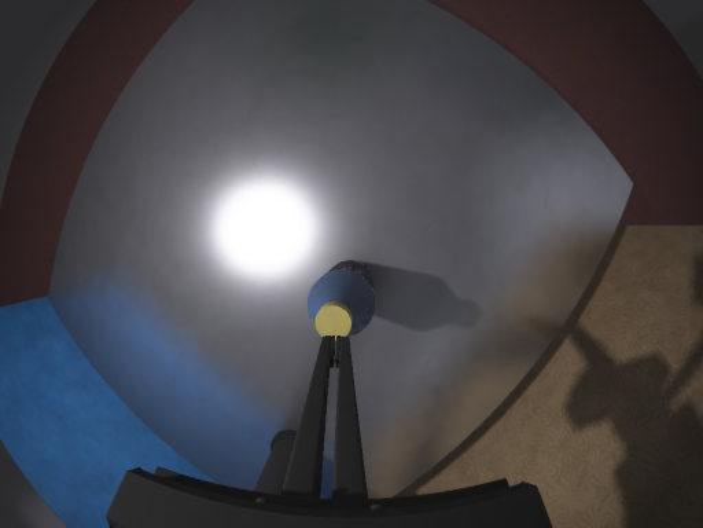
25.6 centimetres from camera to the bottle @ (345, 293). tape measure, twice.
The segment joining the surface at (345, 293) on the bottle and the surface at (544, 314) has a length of 38.1 centimetres.
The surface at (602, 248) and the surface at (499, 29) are 170.5 centimetres apart.
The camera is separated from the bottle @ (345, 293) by 25.6 centimetres.
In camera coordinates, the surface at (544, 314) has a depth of 40.9 centimetres.
